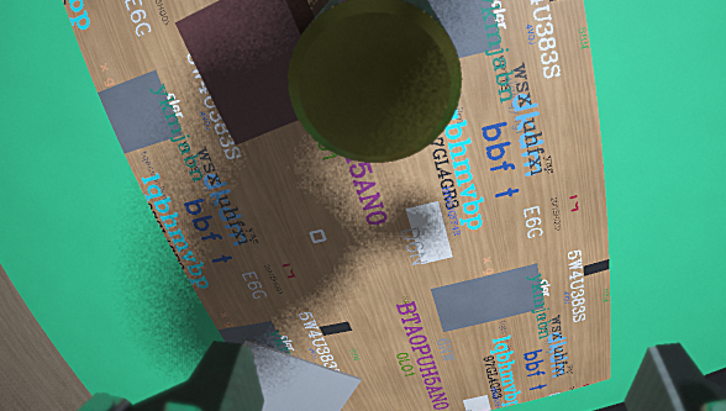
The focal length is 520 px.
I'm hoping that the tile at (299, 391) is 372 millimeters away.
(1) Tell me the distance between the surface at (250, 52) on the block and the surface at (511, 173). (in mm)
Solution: 172
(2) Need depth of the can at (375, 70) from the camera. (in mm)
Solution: 148
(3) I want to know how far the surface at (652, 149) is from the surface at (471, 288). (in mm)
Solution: 155
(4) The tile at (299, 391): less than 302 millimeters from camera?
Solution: No
